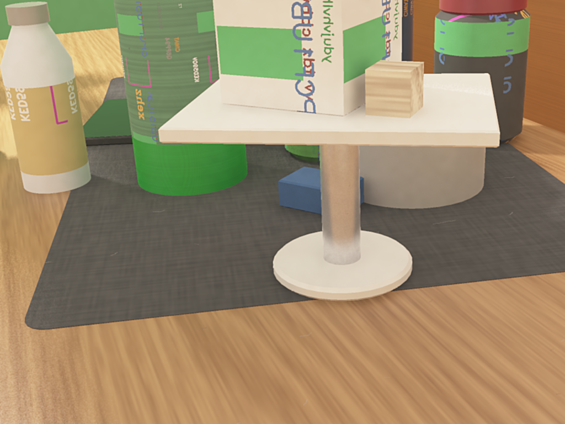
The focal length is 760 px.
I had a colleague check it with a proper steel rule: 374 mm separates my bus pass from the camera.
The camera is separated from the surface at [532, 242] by 466 mm.
